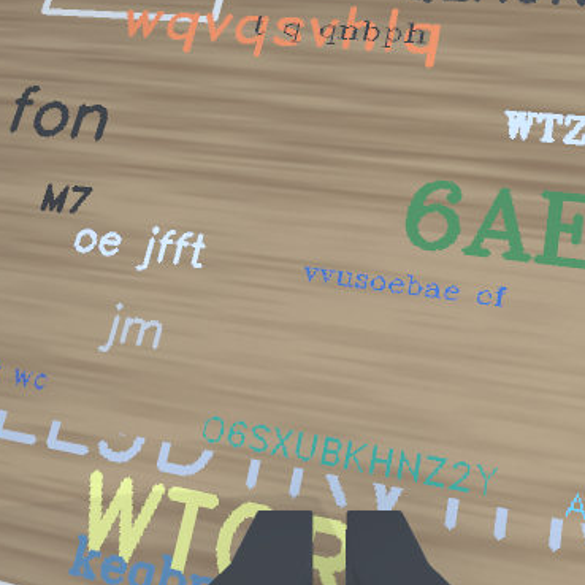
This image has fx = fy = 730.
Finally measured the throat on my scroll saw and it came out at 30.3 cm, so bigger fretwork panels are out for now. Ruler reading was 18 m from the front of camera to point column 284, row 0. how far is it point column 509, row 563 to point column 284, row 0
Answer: 13.5 cm
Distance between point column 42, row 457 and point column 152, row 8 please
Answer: 11.2 cm
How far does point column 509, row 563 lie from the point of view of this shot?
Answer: 12.8 cm
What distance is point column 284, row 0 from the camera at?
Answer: 18 m can't be right. It looks like about 17.7 cm.
